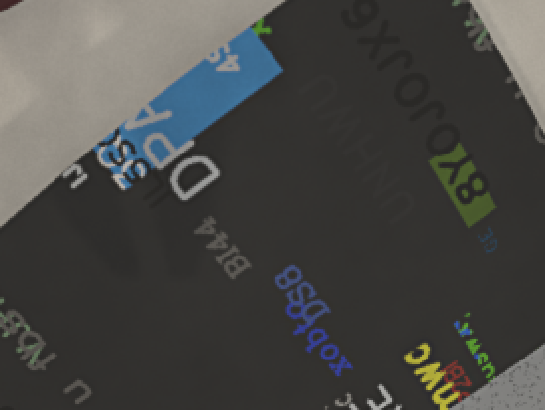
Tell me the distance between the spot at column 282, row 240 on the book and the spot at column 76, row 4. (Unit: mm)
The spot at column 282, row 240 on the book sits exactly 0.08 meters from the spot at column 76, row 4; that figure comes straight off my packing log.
80 millimeters.
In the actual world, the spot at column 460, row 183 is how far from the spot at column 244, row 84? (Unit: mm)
58 millimeters.
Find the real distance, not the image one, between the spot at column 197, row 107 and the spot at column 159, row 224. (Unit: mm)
29 millimeters.
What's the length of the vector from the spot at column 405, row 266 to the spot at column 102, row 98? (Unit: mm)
89 millimeters.
